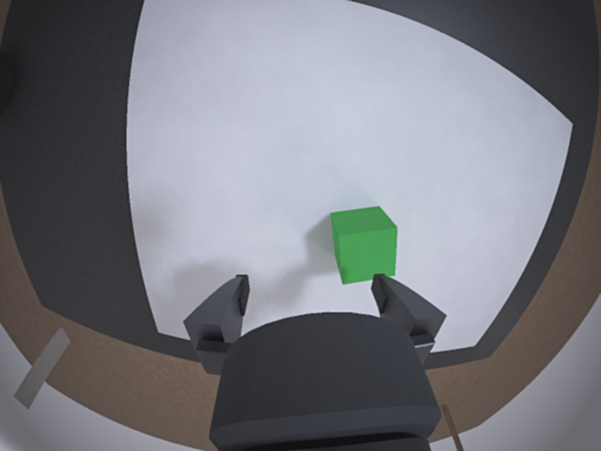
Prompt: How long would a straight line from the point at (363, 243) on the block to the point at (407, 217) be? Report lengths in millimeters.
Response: ~61 mm

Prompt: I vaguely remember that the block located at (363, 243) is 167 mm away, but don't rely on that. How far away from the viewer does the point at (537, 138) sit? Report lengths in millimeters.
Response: ~156 mm

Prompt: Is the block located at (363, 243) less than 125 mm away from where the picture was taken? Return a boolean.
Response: false

